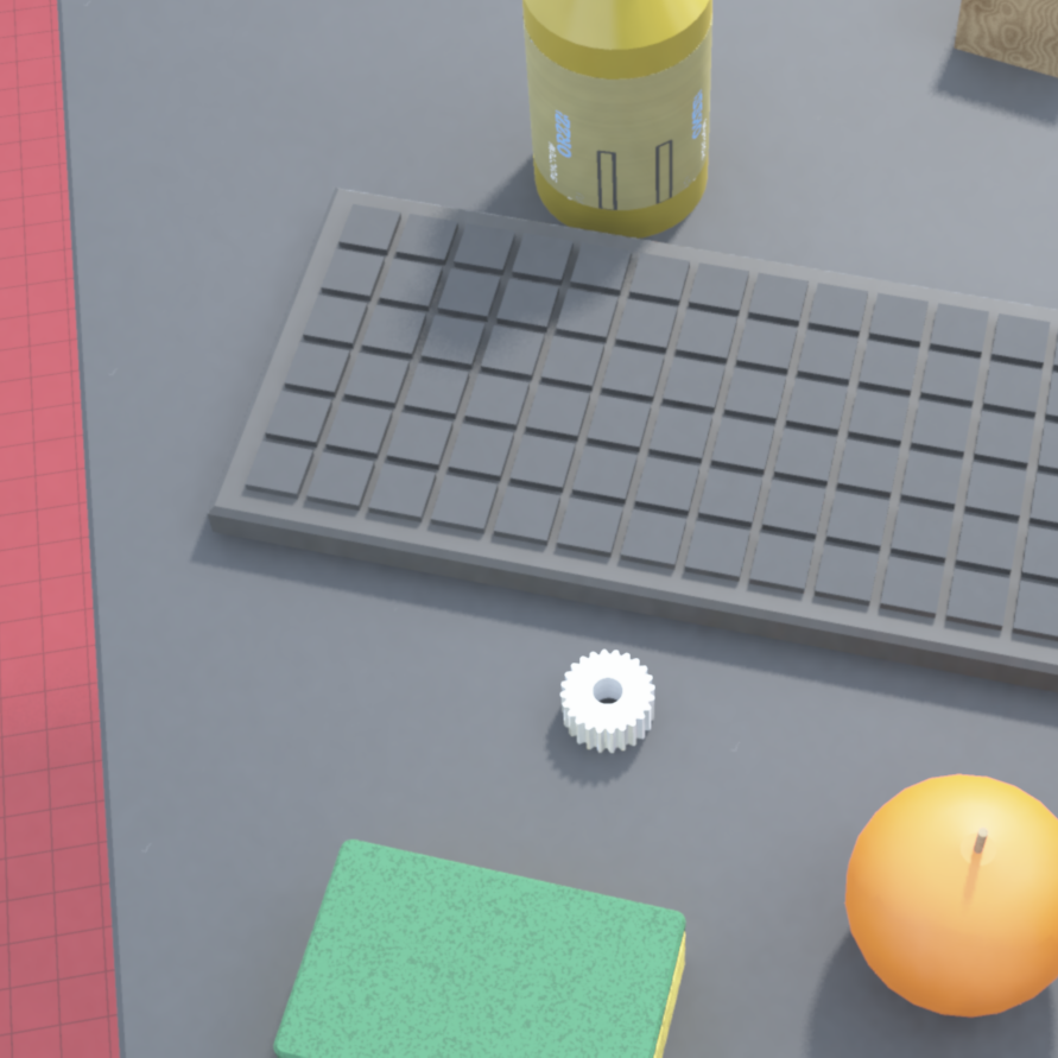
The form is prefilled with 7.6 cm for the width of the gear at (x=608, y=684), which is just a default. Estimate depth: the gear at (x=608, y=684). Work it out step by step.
True size ≈ 2.6 cm
Opposite edges: (562, 701), (653, 701)
Size in the image = 653 - 562 = 91 px
Focal length ≈ 2200 px
Distance from the camera = focal length · true size / size in the image = 2200 · 2.6 / 91 = 62.9 cm
